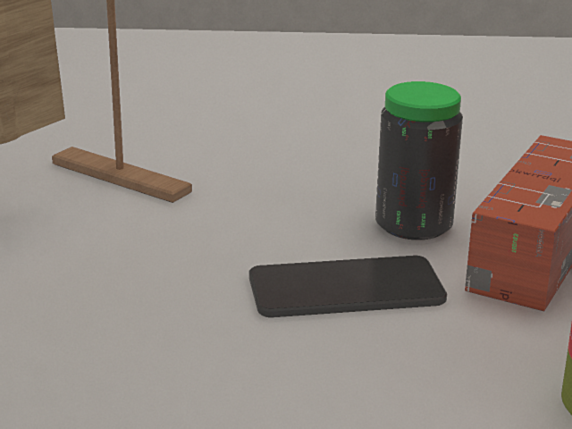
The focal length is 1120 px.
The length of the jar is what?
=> about 14.1 cm
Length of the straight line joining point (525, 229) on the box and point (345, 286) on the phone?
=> about 15.3 cm
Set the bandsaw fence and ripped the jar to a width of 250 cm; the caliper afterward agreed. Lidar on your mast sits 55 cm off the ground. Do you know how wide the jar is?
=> Roughly 7 cm. The 250 cm figure must have the wrong number or unit.
